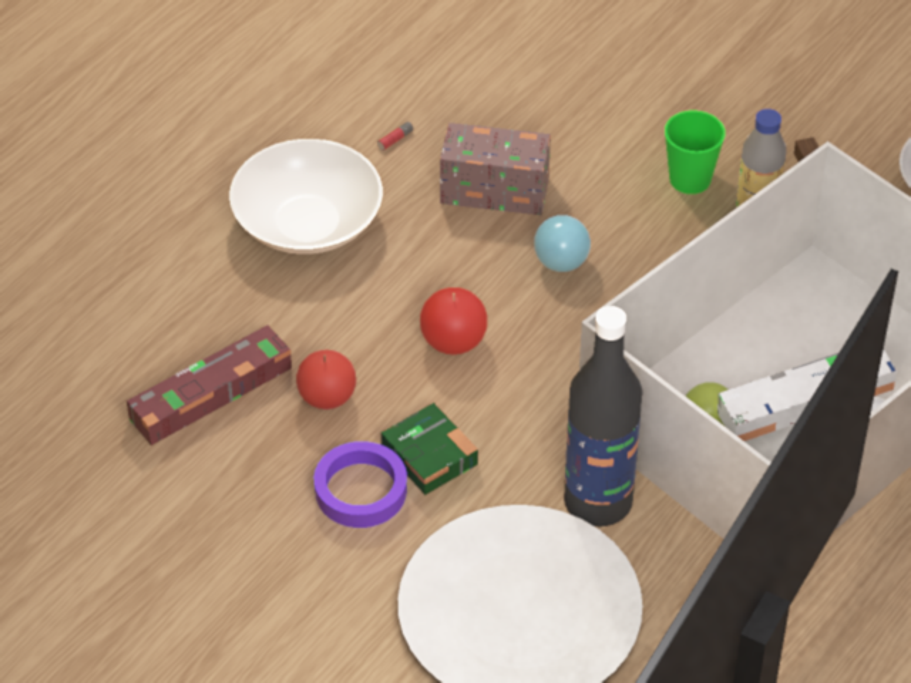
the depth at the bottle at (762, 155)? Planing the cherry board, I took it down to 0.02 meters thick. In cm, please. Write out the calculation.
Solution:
Physical span ≈ 5.1 cm
Edges: (741, 156), (785, 162)
Span in pixels = sqrt((785 - 741)^2 + (162 - 156)^2) = 44 px
Focal length ≈ 2530 px
Distance from the camera = focal length * physical span / span in pixels = 2530 * 5.1 / 44 = 293.2 cm
